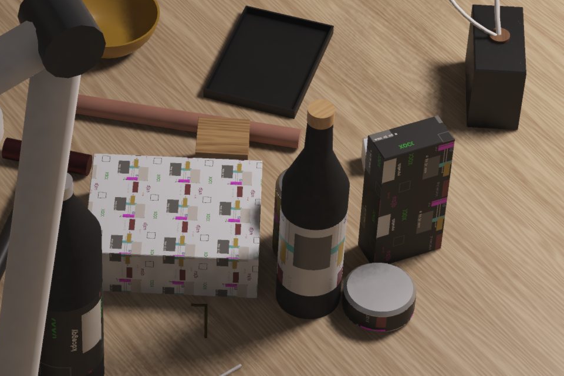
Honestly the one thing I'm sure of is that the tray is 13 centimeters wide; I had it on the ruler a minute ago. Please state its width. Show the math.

True span ≈ 13.0 cm, as given
Answer: 13.0 cm
